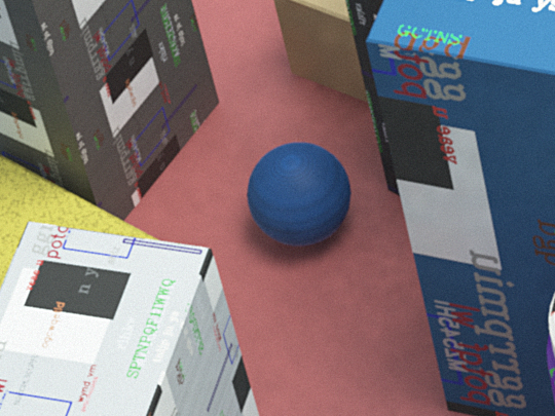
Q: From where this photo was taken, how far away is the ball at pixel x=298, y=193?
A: 1.58 m
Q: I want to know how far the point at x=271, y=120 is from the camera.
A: 1.65 m
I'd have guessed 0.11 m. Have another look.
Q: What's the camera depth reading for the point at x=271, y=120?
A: 1.65 m
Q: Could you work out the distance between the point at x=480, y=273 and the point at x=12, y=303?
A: 0.19 m
